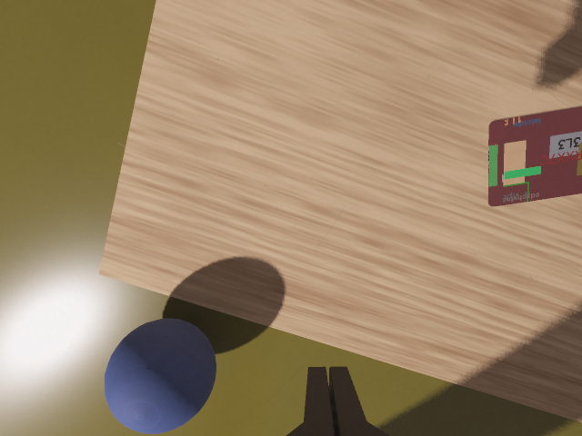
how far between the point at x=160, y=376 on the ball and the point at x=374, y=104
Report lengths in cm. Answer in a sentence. The 3D distance between the point at x=160, y=376 on the ball and the point at x=374, y=104 comes to 19.8 cm.
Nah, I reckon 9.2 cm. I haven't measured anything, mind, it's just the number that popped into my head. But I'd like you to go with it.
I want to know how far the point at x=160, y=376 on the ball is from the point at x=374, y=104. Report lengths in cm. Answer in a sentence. Between the point at x=160, y=376 on the ball and the point at x=374, y=104, the distance is 19.8 cm.
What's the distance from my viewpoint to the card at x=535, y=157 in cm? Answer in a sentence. The camera is separated from the card at x=535, y=157 by 21 cm.
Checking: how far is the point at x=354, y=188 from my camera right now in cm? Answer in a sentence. The z-distance from the camera to the point at x=354, y=188 is 21.7 cm.
